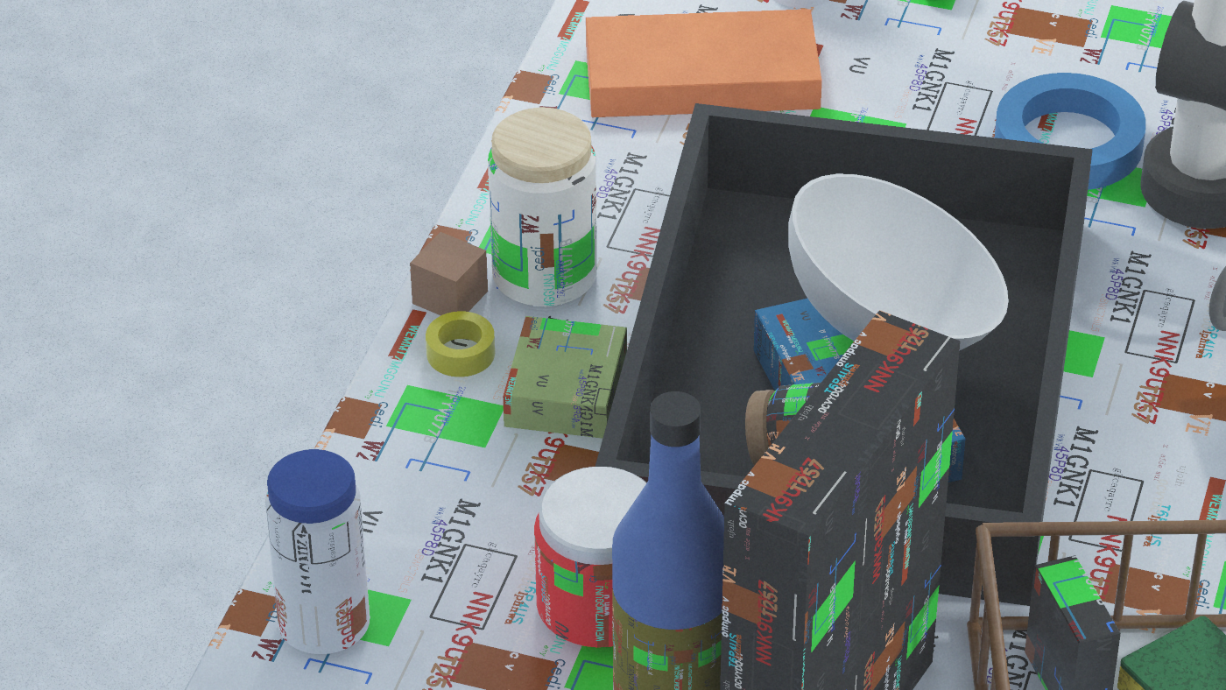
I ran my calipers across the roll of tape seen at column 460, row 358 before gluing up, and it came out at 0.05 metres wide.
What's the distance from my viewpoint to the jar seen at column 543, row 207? 2.51 metres from the camera.
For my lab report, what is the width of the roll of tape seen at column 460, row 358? 0.05 metres wide.
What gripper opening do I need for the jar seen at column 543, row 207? 0.08 metres wide.
